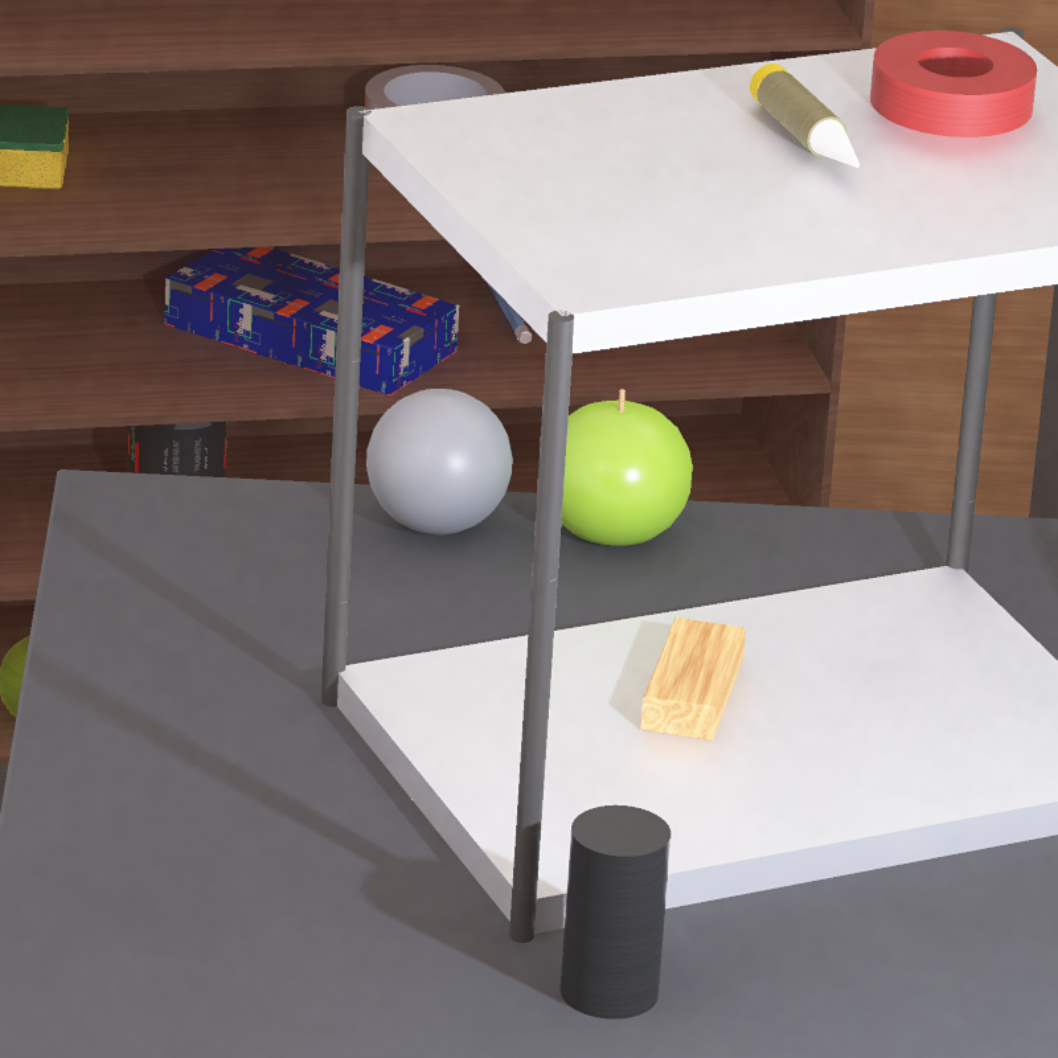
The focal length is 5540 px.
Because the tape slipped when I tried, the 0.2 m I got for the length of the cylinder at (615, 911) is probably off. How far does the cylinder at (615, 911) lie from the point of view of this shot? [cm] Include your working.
True span ≈ 8.4 cm
Edge pixels: (607, 1017), (622, 806)
Span in the image = √((622 − 607)² + (1017 − 806)²) = 212 px
Distance from the camera = focal length × true span / span in the image = 5540 × 8.4 / 212 = 219.5 cm
